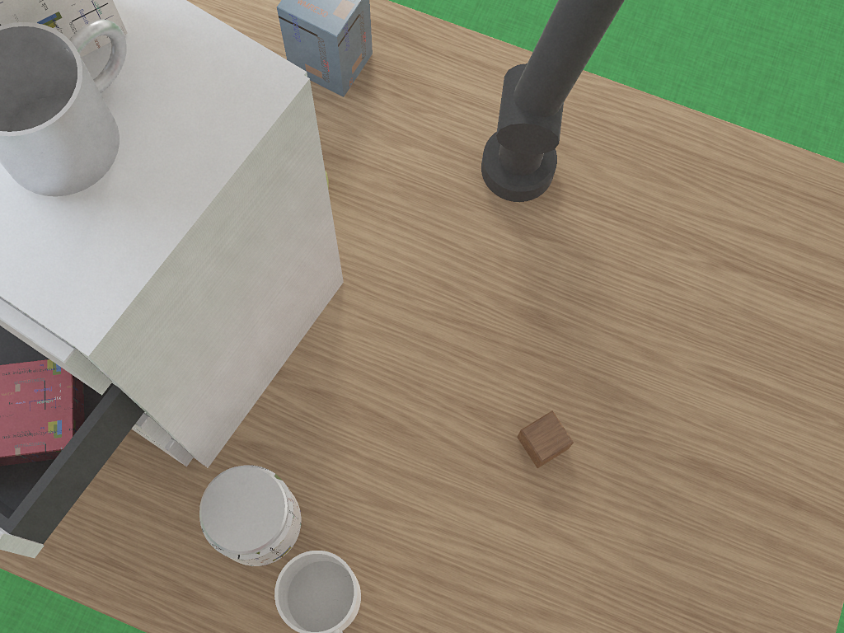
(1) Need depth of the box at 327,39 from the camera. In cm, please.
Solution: 108.2 cm
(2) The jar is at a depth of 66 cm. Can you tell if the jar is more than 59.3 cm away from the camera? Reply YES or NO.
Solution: YES
